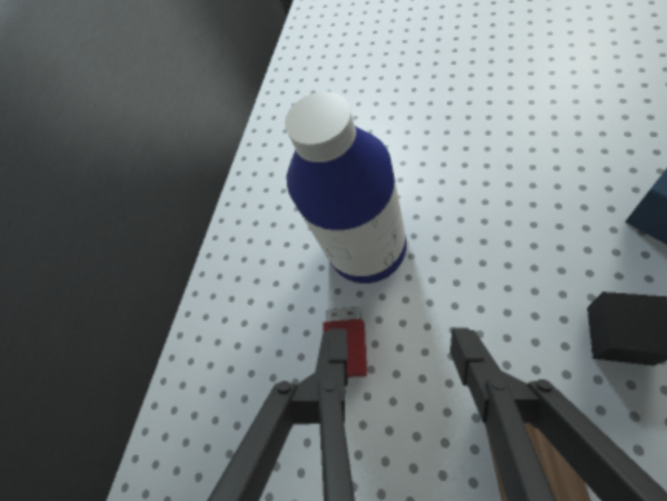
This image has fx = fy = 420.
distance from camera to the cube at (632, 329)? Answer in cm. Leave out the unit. 21.3
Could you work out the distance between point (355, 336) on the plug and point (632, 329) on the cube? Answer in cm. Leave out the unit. 14.6
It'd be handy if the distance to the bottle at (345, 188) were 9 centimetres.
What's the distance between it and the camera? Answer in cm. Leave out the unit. 19.5
